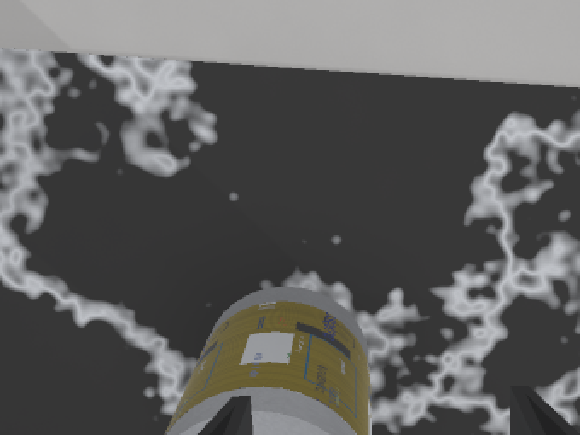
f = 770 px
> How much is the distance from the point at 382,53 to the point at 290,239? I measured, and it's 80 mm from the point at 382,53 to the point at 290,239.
80 mm
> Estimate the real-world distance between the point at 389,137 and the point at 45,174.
132 mm
